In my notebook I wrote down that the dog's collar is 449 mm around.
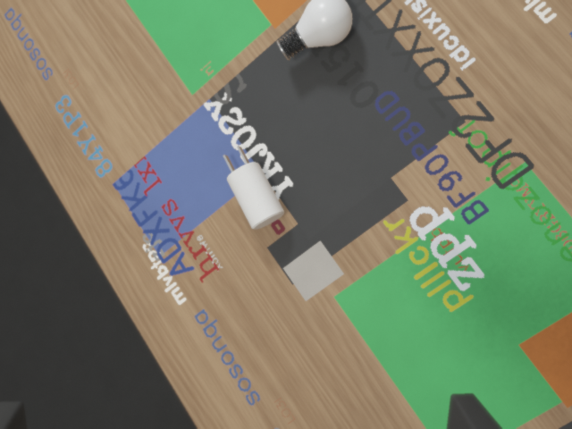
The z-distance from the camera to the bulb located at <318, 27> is 373 mm.
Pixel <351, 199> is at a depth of 395 mm.
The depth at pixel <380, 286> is 388 mm.
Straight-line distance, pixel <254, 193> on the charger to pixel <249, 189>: 5 mm.
